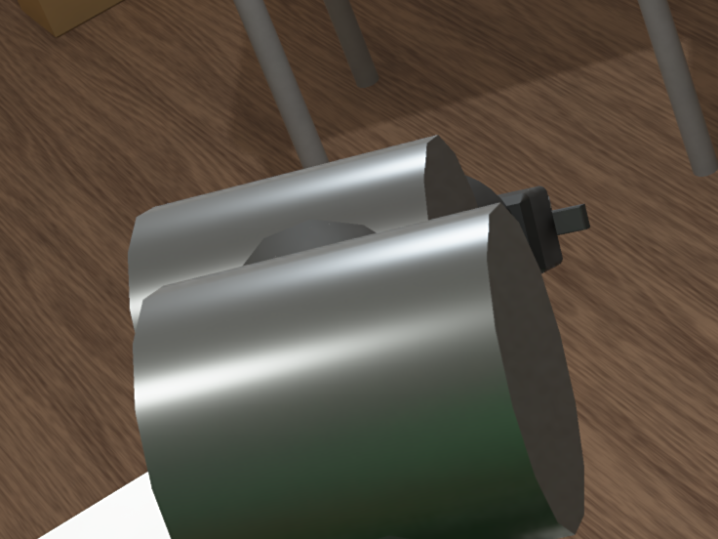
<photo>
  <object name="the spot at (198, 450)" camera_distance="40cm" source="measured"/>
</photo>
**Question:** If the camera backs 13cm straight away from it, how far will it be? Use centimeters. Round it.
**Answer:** 53

